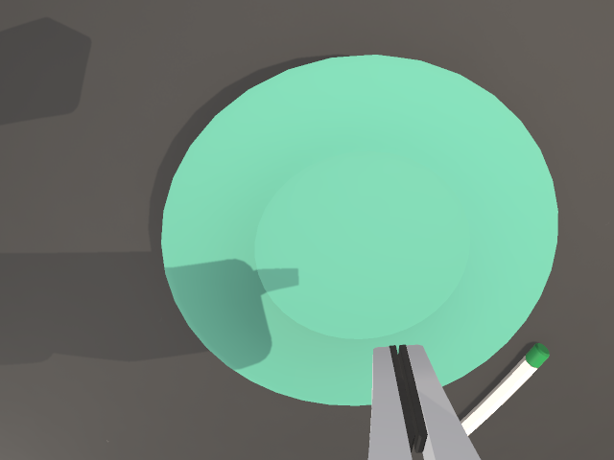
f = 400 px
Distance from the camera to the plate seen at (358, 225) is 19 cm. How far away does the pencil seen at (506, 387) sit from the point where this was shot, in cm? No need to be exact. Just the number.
24

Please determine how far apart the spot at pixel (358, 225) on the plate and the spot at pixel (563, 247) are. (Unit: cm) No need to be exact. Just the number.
12

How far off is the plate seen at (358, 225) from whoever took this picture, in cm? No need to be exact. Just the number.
19

